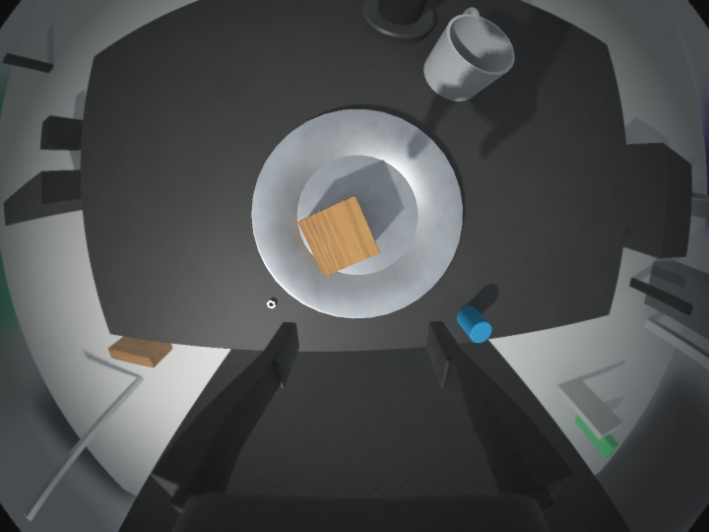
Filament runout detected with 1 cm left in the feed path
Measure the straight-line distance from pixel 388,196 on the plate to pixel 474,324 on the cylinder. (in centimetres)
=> 18
